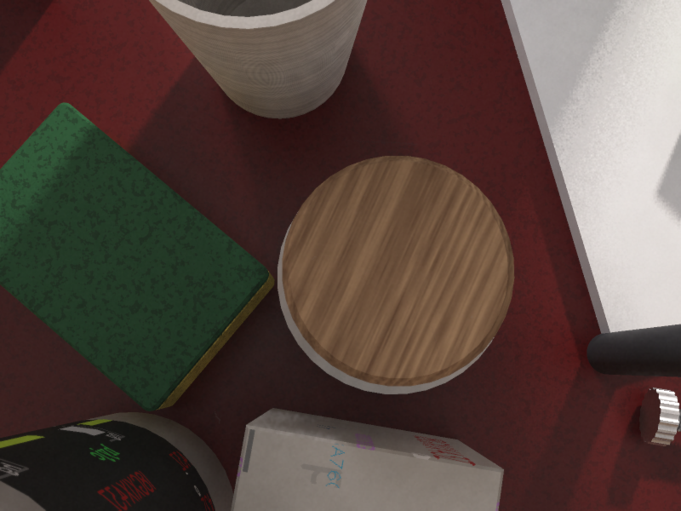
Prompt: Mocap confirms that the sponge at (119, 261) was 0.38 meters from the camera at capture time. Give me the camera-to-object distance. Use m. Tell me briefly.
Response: The camera is separated from the sponge at (119, 261) by 0.38 meters.

